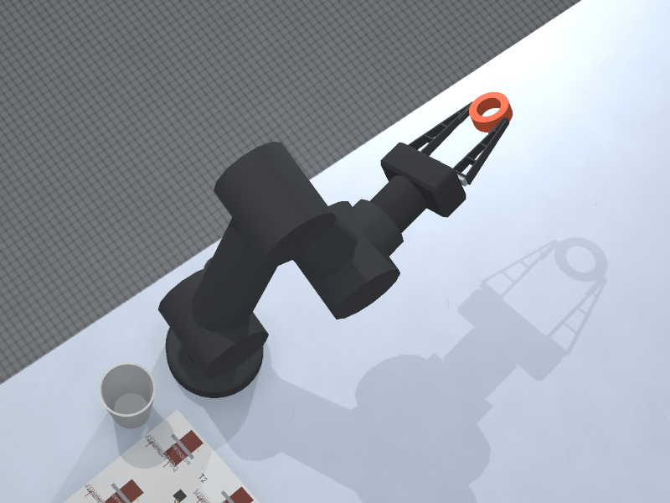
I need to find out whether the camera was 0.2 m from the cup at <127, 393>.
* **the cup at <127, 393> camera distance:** 2.5 m.
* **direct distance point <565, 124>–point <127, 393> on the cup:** 0.7 m.
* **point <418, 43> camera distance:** 3.5 m.
